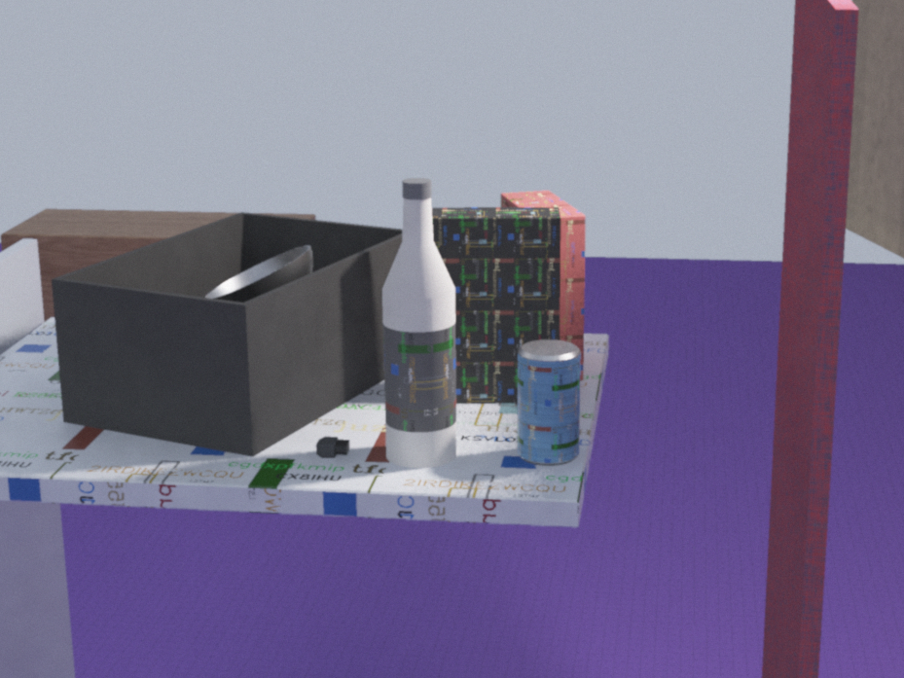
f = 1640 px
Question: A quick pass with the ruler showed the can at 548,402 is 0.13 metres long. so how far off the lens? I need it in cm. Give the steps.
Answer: Actual size ~ 13.0 cm (as stated)
Opposite edges: (549, 339), (549, 465)
Size in pixels = 465 - 339 = 126 px
Distance from the camera = focal length * actual size / size in pixels = 1640 * 13.0 / 126 = 169.2 cm
